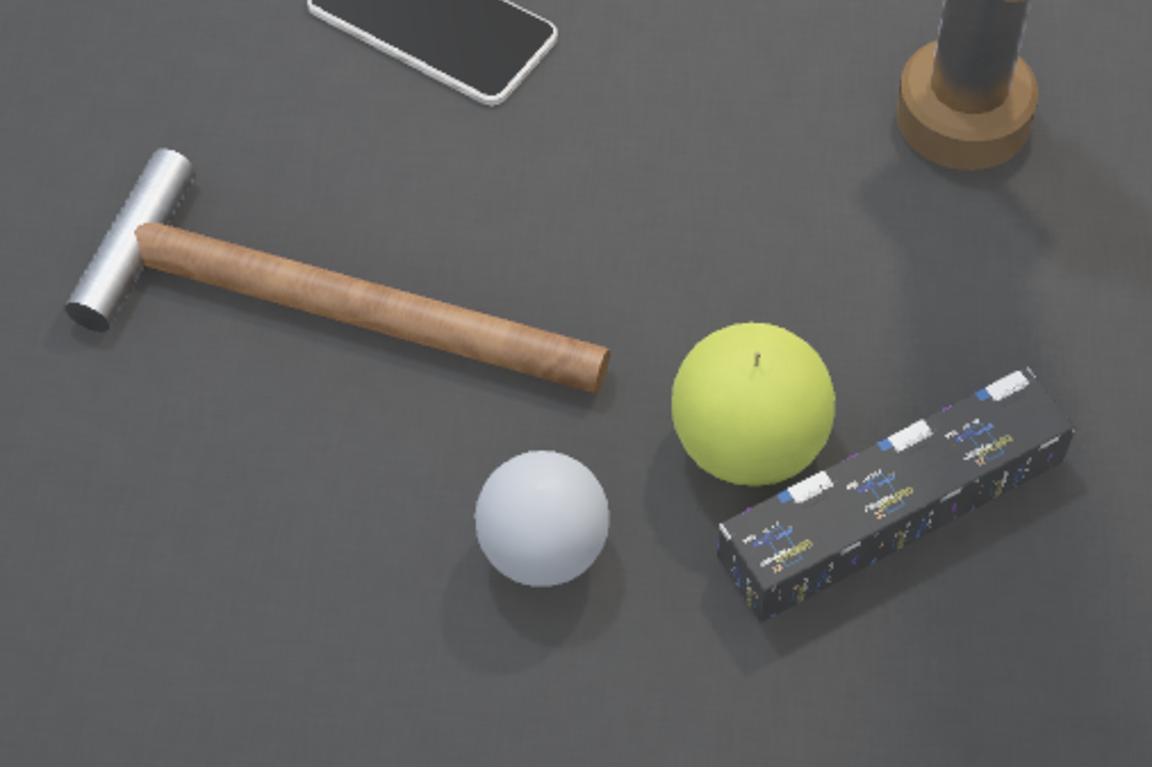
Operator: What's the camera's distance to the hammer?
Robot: 112.5 centimeters.
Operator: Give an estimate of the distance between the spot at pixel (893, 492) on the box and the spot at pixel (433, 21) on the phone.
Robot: 42.1 centimeters.
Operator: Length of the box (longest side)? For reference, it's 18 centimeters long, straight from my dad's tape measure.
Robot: 18 centimeters.
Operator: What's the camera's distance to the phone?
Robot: 119.2 centimeters.
